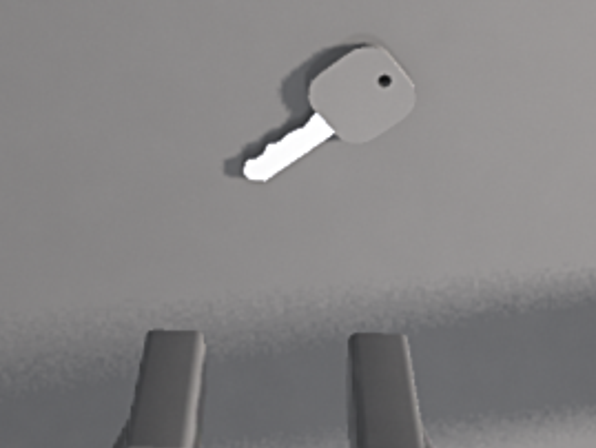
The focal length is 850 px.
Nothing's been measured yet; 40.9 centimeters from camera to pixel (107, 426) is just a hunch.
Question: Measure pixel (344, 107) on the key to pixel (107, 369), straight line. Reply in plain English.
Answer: In the real scene, pixel (344, 107) on the key and pixel (107, 369) are separated by 13.5 centimeters, point to point.

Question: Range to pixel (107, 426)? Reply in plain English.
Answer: The z-distance from the camera to pixel (107, 426) is 32.3 centimeters.

